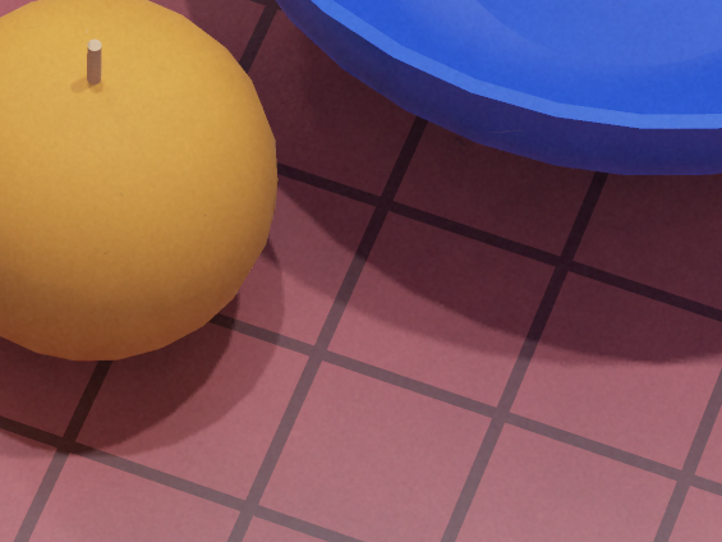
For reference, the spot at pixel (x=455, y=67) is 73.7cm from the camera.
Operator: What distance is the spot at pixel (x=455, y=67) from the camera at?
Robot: 73.7cm.
